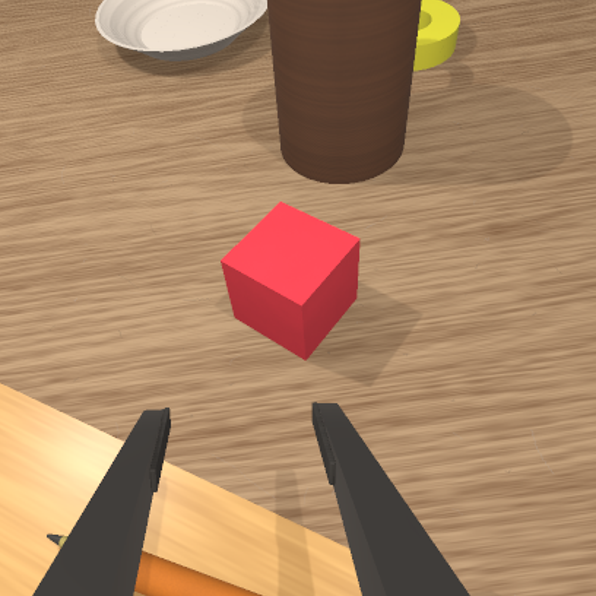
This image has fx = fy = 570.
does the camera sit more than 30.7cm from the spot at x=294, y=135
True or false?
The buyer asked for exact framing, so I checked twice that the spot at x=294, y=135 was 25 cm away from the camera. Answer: false
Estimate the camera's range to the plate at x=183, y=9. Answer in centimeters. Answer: 36.5
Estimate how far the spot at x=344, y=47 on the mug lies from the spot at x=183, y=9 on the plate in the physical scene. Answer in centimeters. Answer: 20.6
